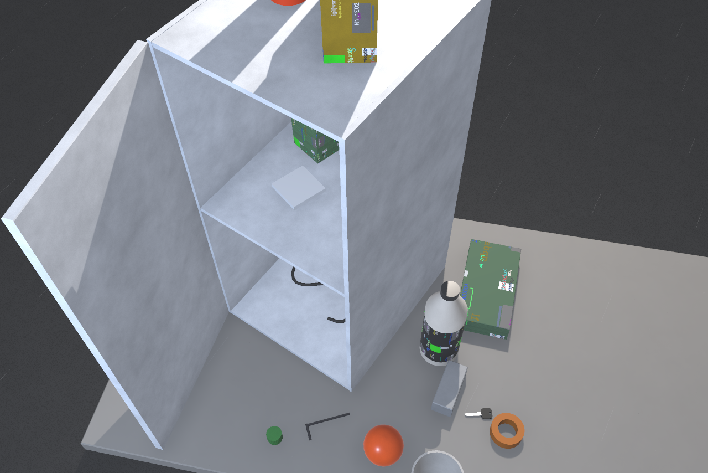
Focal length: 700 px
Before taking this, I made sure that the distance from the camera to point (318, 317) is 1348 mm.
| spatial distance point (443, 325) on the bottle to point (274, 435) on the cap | 344 mm. |
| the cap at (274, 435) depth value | 1198 mm. |
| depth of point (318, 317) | 1348 mm. |
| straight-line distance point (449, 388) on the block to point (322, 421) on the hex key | 230 mm. |
